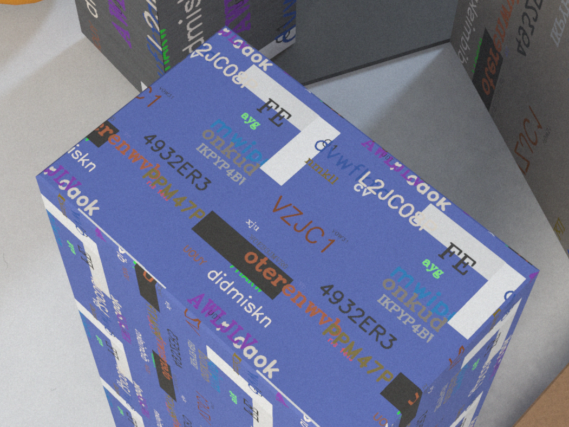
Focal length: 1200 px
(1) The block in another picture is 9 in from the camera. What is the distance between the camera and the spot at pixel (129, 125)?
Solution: About 12 in.
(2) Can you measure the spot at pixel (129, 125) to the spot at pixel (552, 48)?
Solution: About 8 in.
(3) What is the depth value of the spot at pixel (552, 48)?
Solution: About 17 in.
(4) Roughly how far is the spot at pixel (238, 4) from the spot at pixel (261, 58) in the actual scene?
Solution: About 7 in.
